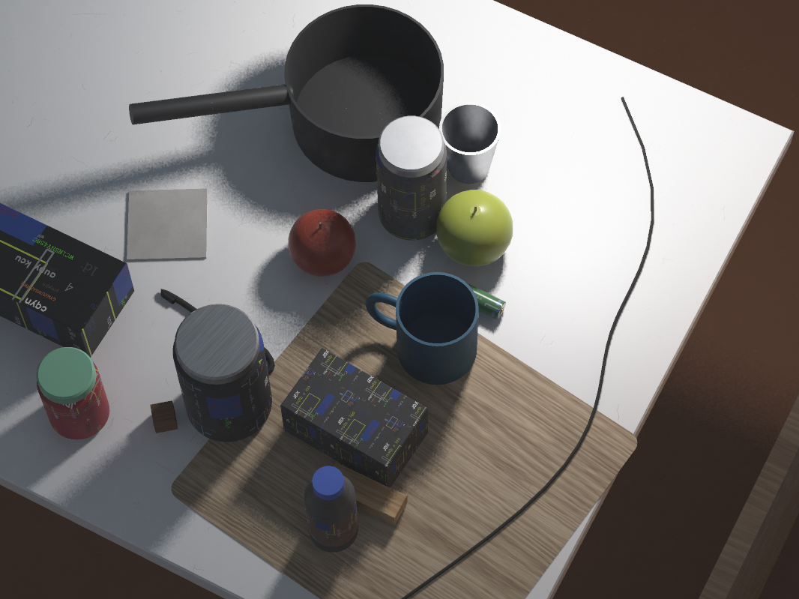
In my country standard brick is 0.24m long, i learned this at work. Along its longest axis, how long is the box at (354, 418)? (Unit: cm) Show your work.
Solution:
Distance ≈ 219.8 cm
Edges: (295, 385), (414, 452)
Apparent size = sqrt((414 - 295)^2 + (452 - 385)^2) = 137 px
Focal length ≈ 2190 px
Real size = distance * apparent size / focal length = 219.8 * 137 / 2190 = 13.8 cm
